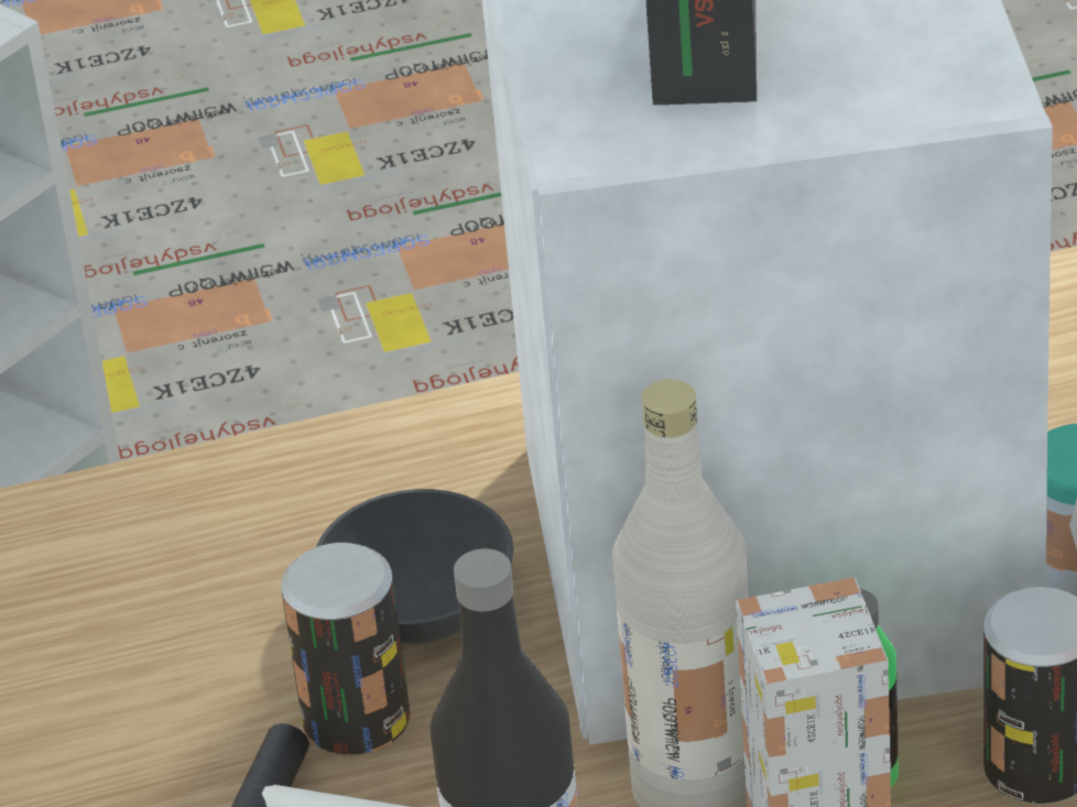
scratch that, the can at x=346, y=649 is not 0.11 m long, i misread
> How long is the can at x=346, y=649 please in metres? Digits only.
0.13
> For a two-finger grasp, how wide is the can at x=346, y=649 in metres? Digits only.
0.06
